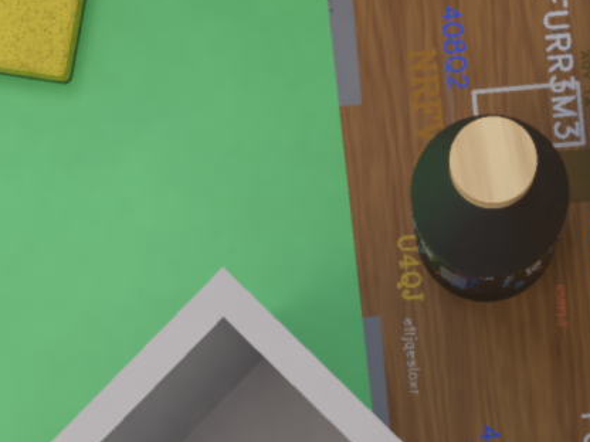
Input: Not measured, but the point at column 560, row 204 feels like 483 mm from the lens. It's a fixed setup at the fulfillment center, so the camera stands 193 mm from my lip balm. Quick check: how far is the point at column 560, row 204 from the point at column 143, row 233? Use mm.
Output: around 226 mm
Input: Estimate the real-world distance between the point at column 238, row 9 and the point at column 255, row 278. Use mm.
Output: around 117 mm
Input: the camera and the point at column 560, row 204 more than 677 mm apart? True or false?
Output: true
